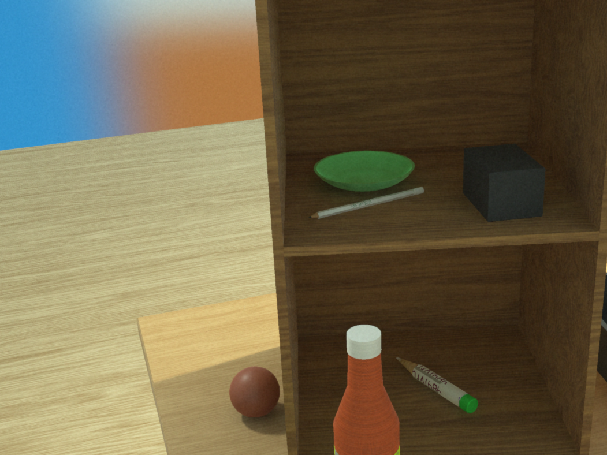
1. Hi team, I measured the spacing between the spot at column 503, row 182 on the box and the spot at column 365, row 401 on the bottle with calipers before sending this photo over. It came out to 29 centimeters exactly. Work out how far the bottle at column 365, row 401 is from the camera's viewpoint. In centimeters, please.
86.7
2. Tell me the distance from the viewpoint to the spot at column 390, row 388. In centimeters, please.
121.2
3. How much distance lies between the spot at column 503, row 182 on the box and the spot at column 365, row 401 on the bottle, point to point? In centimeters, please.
29
